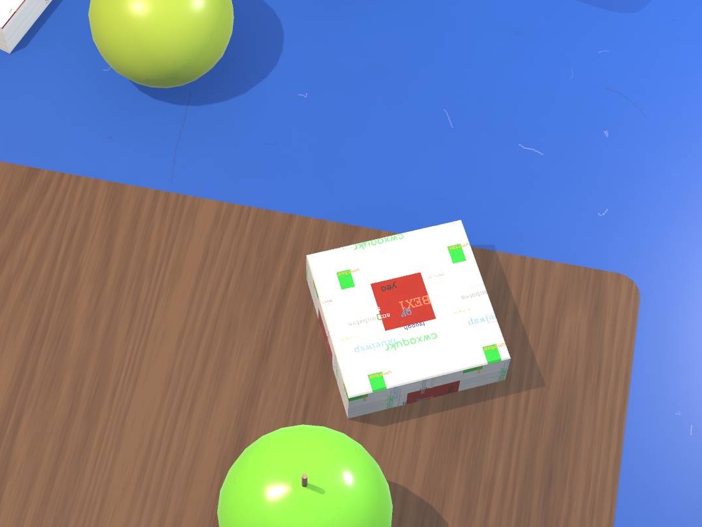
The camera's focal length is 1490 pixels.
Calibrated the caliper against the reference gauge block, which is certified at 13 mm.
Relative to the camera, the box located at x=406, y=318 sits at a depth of 728 mm.
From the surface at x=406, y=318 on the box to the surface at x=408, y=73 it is 169 mm.
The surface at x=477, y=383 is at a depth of 736 mm.
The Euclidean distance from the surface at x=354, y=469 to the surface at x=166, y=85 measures 258 mm.
